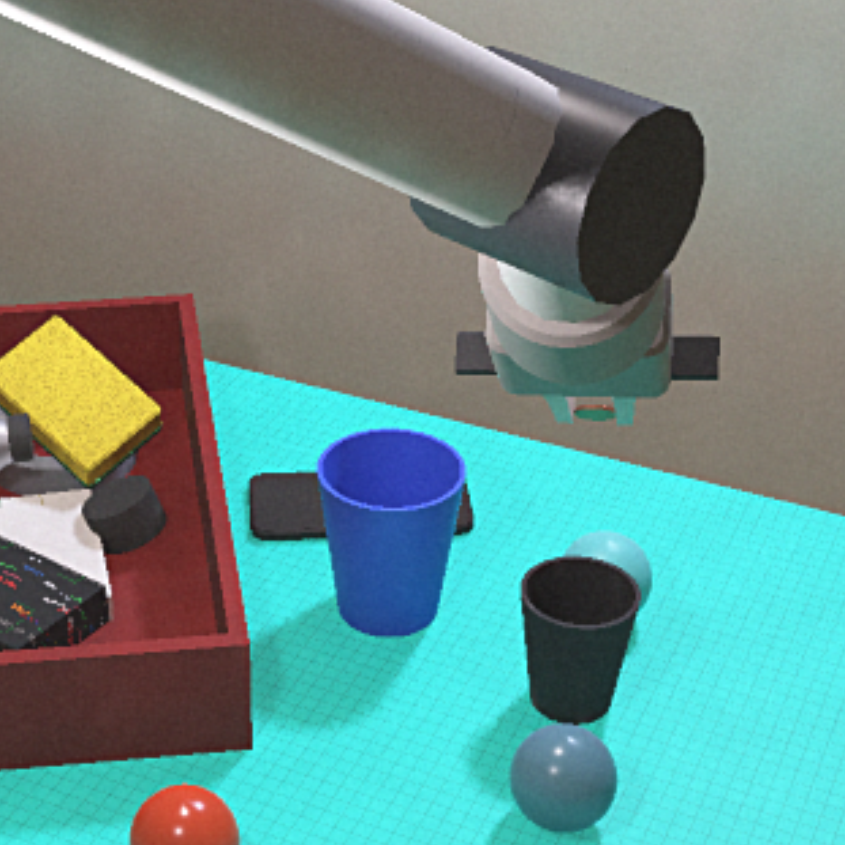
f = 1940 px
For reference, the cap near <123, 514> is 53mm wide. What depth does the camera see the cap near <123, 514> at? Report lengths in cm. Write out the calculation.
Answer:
True span = 5.3 cm (your figure)
Edges: (93, 529), (156, 498)
Span in pixels = √((156 − 93)² + (529 − 498)²) = 70 px
Depth = focal length × true span / span in pixels = 1940 × 5.3 / 70 = 146.9 cm
